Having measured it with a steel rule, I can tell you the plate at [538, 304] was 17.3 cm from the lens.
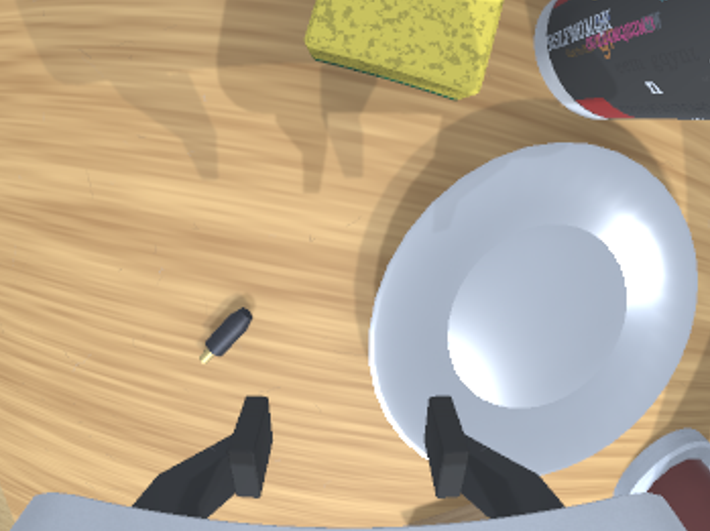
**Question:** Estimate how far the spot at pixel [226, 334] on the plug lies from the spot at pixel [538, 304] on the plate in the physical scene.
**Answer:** about 12.7 cm

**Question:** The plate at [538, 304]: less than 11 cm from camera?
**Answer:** nope

